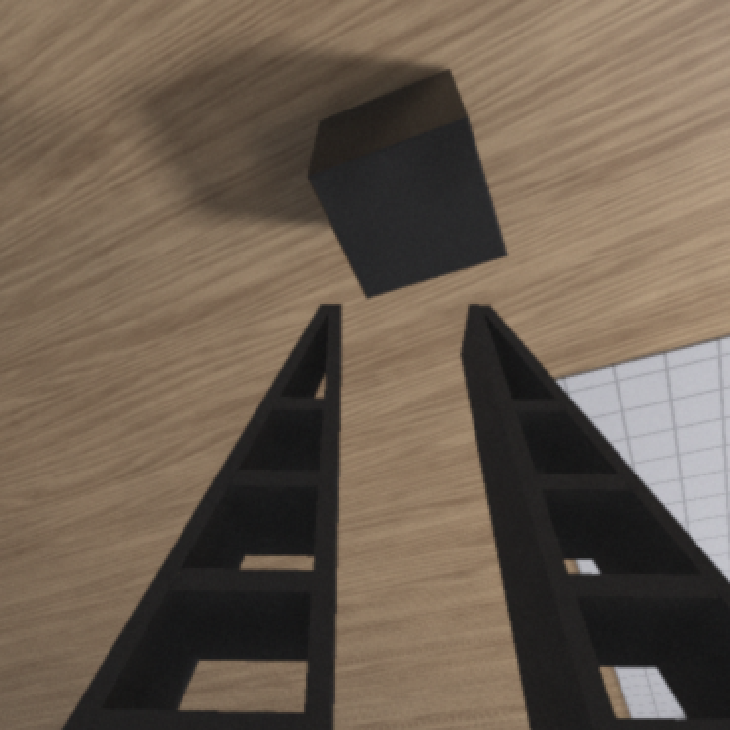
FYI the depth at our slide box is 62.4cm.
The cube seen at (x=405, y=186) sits 12.5cm from the camera.
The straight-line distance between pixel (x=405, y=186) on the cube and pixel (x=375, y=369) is 10.3cm.
